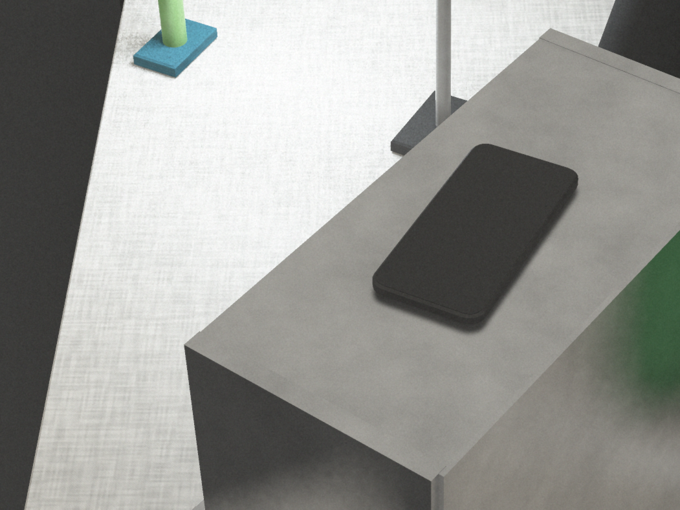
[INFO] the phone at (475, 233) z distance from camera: 116.9 cm
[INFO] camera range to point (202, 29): 199.4 cm
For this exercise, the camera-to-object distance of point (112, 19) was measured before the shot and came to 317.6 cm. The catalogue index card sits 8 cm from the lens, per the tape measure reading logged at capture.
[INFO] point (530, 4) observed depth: 203.1 cm
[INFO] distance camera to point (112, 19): 317.6 cm
